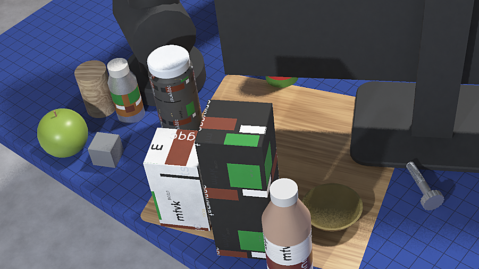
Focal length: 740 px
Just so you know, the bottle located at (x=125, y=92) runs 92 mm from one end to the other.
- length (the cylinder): 78 mm.
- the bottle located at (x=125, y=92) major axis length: 92 mm.
